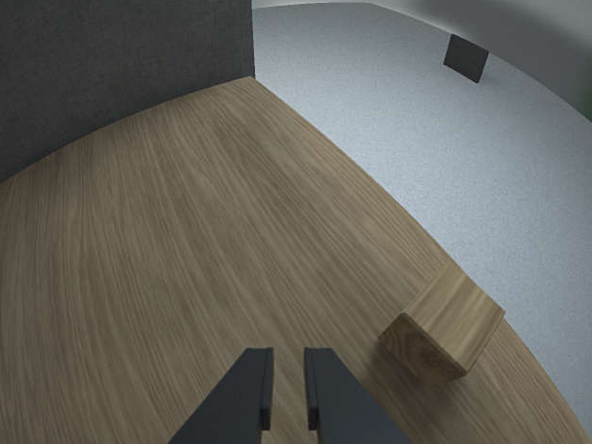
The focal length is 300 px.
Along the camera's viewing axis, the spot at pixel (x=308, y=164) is 223 millimetres out.
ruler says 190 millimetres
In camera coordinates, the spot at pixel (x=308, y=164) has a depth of 190 millimetres.
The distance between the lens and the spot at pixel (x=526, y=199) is 1055 millimetres.
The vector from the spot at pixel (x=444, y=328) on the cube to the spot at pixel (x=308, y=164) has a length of 132 millimetres.
